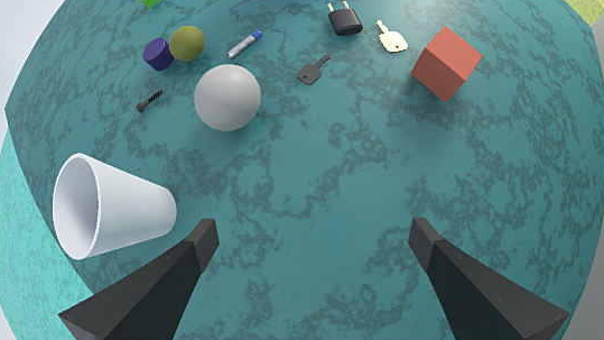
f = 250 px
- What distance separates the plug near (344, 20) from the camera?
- 229 mm.
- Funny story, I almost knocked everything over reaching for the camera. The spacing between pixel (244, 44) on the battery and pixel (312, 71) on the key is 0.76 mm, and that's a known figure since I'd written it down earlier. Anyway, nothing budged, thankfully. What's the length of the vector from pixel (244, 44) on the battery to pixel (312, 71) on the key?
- 0.76 mm can't be right. It looks like about 83 mm.
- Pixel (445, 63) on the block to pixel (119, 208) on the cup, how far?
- 284 mm.
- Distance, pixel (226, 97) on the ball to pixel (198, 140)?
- 78 mm.
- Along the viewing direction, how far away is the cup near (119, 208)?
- 137 mm.
